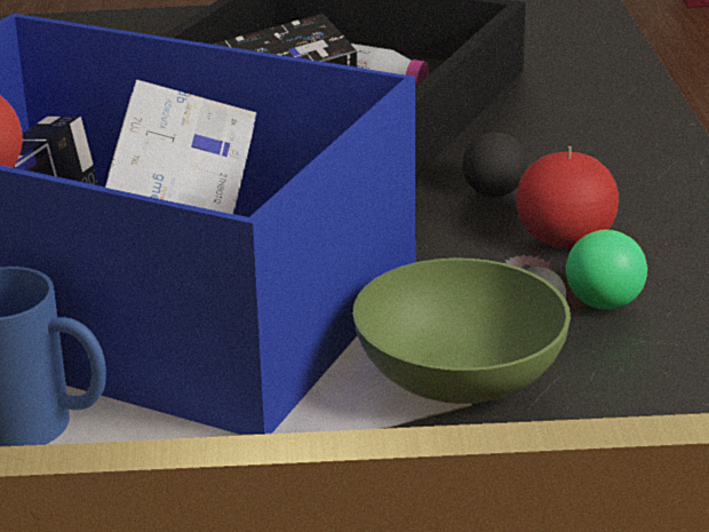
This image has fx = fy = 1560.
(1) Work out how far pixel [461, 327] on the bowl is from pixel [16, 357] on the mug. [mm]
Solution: Looks like 340 mm.
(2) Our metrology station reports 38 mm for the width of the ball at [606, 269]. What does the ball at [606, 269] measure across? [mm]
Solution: 38 mm wide.
